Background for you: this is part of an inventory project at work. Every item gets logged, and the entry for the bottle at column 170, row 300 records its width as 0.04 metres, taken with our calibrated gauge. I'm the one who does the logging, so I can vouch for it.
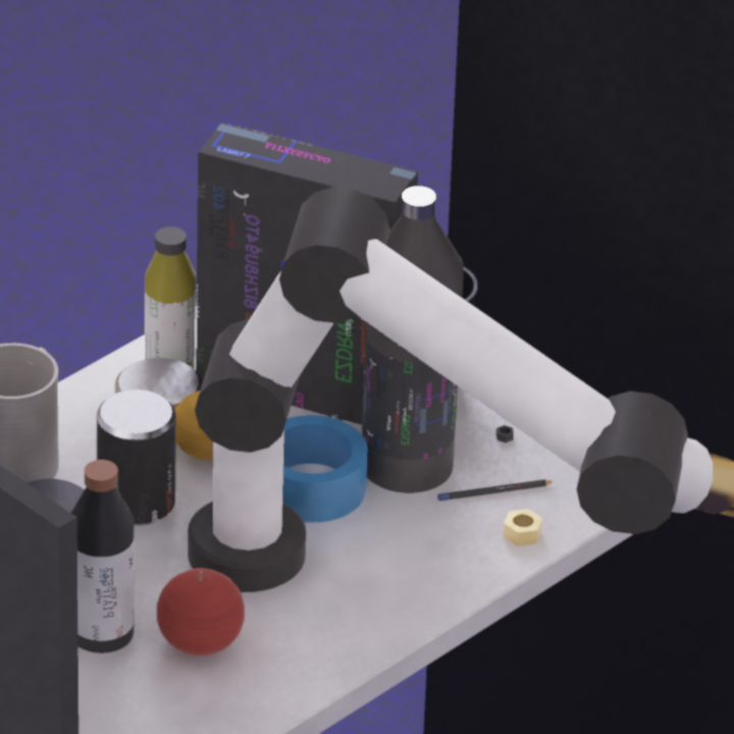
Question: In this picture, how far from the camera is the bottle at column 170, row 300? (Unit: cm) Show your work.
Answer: Real span = 4.0 cm (from the question)
Opposite edges: (145, 298), (195, 298)
Apparent span = 195 − 145 = 50 px
Focal length ≈ 4720 px
Depth = focal length × real span ÷ apparent span = 4720 × 4.0 ÷ 50 = 377.6 cm
